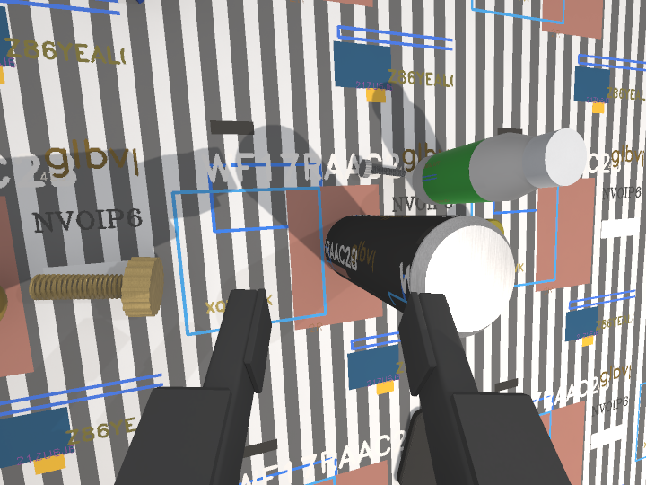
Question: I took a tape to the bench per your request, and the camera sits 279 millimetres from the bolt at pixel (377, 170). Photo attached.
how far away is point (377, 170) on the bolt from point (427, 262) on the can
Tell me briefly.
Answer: The distance from point (427, 262) on the can to point (377, 170) on the bolt is 162 millimetres.

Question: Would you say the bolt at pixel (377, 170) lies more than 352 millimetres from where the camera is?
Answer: no

